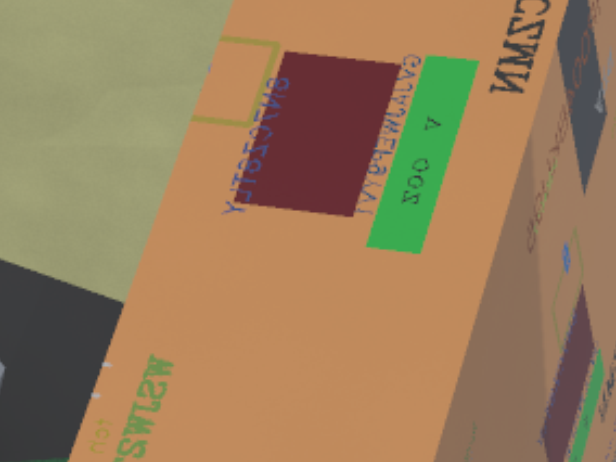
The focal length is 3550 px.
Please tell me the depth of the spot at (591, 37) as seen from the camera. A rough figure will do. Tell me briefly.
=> The spot at (591, 37) has a depth from the camera of 65 centimetres.
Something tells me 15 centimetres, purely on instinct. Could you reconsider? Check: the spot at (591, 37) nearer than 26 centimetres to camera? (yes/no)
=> No
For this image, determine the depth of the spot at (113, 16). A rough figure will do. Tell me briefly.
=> The camera is separated from the spot at (113, 16) by 86 centimetres.
